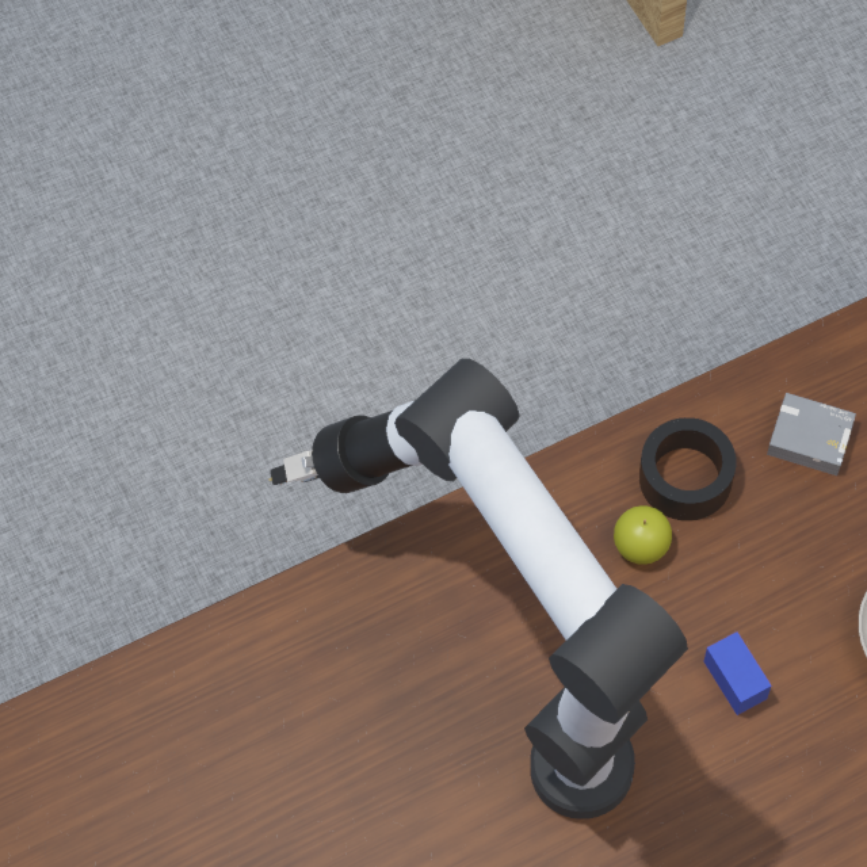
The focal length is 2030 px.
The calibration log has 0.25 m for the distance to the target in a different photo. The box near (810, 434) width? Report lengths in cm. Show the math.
Depth: about 232.7 cm
Endpoints: (777, 423), (845, 444)
Apparent size = sqrt((845 - 777)^2 + (444 - 423)^2) = 71 px
Actual size = depth * apparent size / focal length = 232.7 * 71 / 2030 = 8.1 cm
